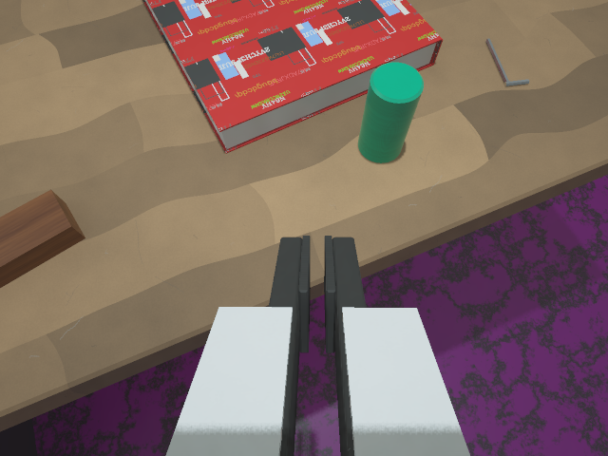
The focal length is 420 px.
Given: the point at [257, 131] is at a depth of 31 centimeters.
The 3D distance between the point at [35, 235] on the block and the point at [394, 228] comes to 23 centimeters.
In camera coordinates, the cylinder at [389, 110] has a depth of 25 centimeters.
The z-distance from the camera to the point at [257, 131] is 31 centimeters.
